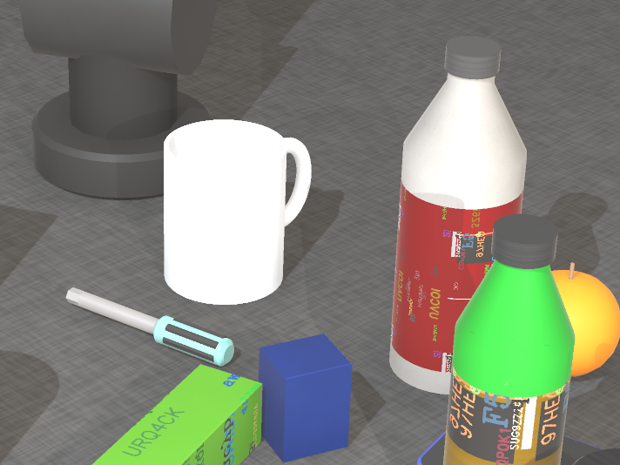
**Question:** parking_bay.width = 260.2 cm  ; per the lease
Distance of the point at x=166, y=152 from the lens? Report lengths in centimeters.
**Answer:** 111.9 cm

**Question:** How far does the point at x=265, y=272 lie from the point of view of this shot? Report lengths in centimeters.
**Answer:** 114.3 cm

